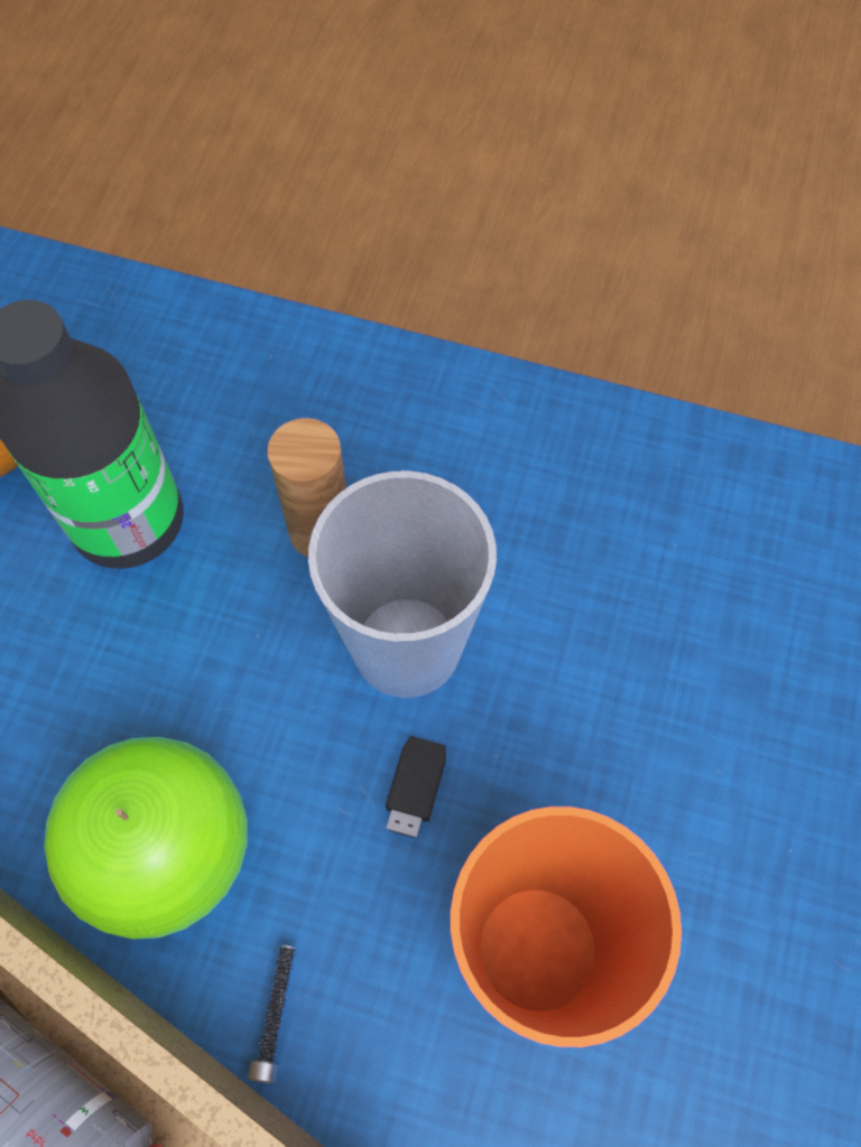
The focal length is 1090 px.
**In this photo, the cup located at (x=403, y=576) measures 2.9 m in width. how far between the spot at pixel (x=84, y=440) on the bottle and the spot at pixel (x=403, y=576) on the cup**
Roughly 6.2 inches.

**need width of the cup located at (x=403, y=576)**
About 2.9 inches, going by the photo. Is 2.9 m a typo?

